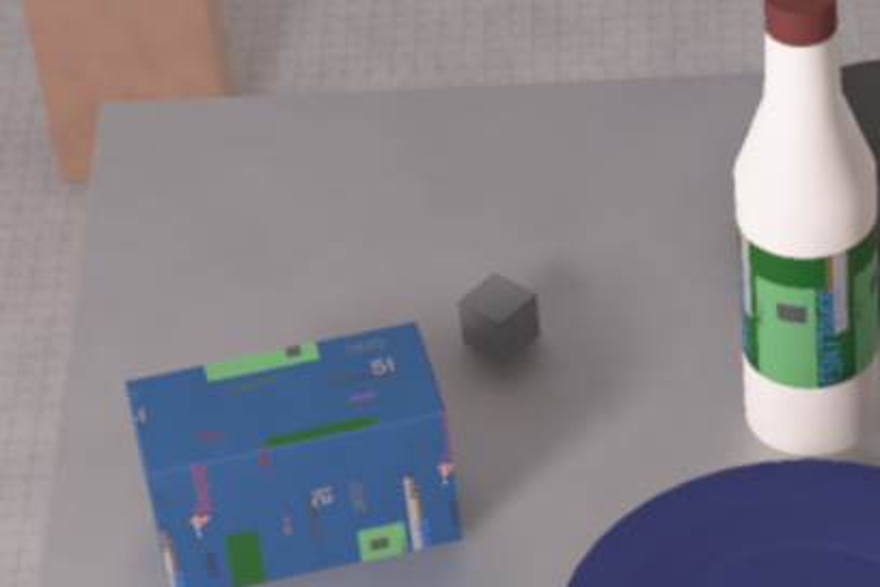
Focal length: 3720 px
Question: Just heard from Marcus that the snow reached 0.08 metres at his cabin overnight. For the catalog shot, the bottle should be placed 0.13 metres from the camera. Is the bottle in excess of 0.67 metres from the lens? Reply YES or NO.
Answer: YES

